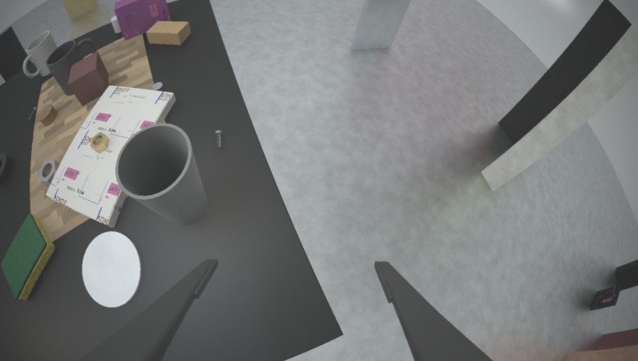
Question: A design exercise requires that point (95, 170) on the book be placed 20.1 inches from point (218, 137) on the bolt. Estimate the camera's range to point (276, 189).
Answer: Roughly 12.6 inches.

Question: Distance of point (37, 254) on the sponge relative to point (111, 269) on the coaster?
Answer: Roughly 5.2 inches.

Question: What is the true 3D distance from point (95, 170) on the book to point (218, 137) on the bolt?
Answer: Around 7.5 inches.

